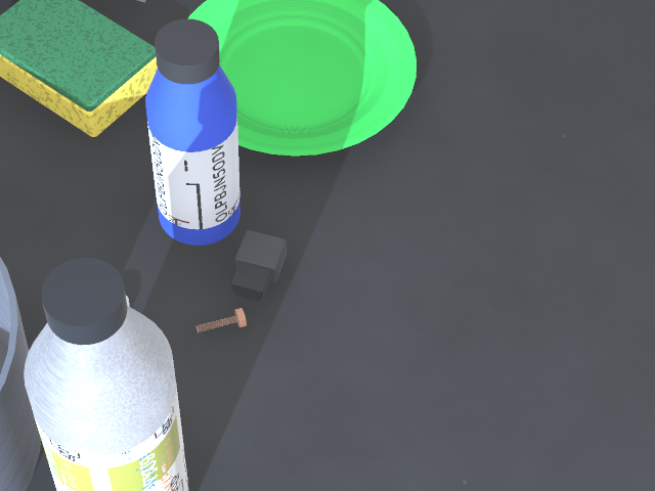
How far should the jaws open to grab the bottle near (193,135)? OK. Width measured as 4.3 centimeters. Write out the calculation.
True span ≈ 4.3 cm (given)
There's nothing to calculate: the width is 4.3 cm.
